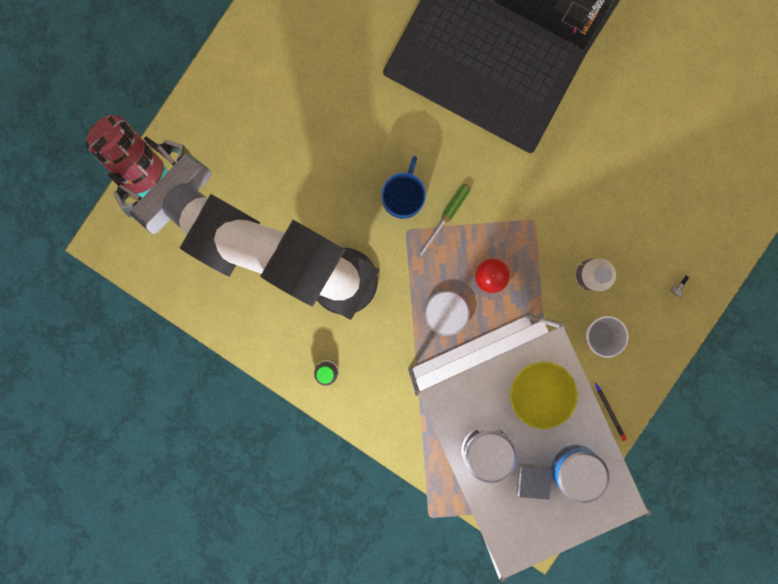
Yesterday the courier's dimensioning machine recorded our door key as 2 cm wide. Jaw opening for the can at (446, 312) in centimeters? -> 8
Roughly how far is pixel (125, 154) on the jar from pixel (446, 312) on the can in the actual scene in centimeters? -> 66
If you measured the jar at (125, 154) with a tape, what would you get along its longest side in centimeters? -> 15
